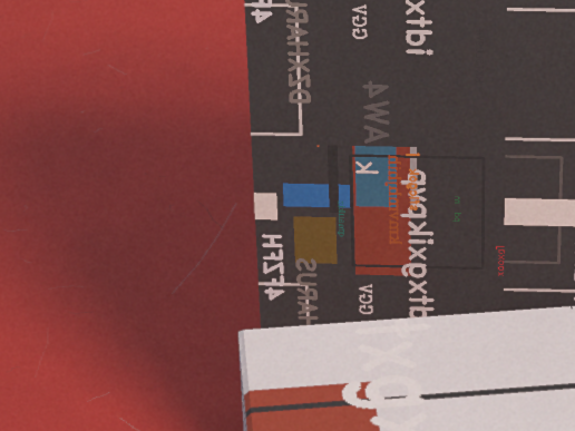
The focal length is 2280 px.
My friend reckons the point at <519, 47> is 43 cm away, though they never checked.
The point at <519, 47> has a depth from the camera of 54.6 cm.
